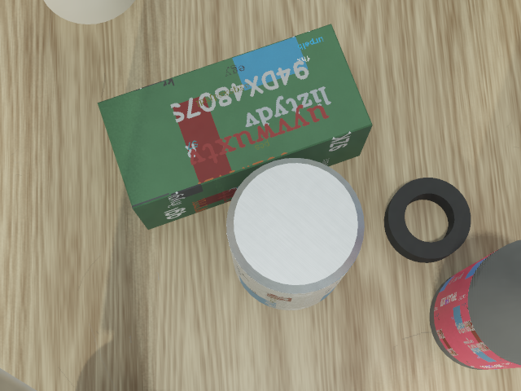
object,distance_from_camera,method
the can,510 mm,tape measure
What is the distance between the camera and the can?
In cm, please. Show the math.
Distance ~ 51.0 cm (from the question)
No estimate is needed, so the answer is 51.0 cm.
